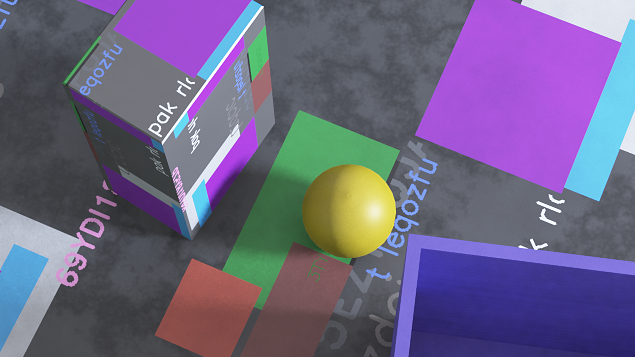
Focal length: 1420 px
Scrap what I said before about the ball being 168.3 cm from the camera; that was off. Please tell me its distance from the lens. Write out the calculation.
Physical span ≈ 5.5 cm
Edge pixels: (302, 214), (395, 208)
Apparent span = √((395 − 302)² + (214 − 208)²) = 93 px
Distance = focal length × physical span / apparent span = 1420 × 5.5 / 93 = 84.0 cm
